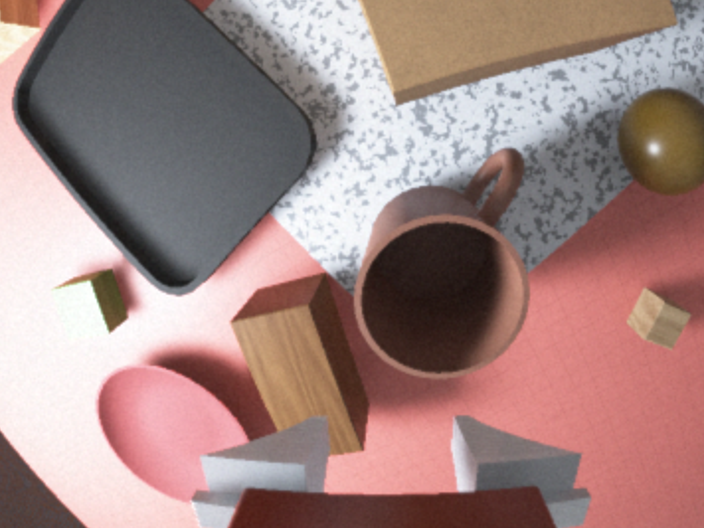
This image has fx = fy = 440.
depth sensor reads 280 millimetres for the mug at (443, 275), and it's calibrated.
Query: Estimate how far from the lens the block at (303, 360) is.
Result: It's 251 millimetres away.
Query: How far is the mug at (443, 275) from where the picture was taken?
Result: 280 millimetres.
